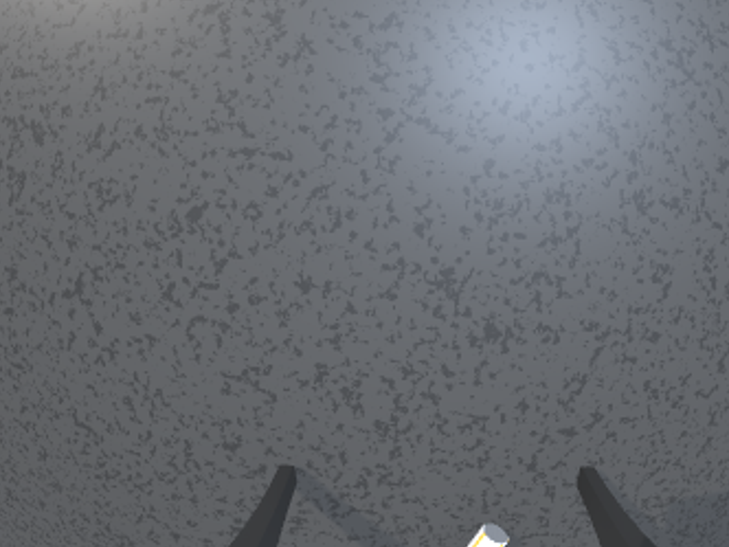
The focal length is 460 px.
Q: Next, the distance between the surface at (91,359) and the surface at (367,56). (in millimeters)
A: 124mm.
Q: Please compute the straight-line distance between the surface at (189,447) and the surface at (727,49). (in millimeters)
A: 213mm.
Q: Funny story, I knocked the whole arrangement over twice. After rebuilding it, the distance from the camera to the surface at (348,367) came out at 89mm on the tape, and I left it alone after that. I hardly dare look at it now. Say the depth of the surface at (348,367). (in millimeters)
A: 89mm.
